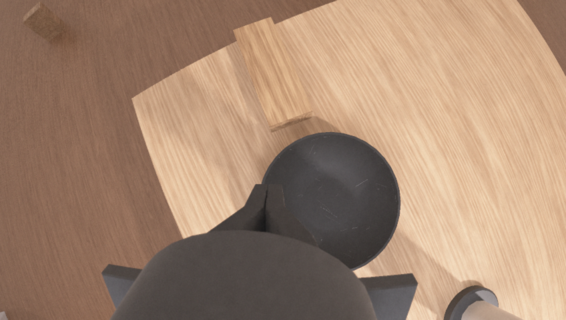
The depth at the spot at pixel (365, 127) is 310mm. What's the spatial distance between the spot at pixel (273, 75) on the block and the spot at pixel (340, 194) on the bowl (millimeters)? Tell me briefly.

I get 144mm.

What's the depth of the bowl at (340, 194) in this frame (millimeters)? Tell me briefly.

296mm.

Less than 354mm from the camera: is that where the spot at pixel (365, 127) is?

Yes.

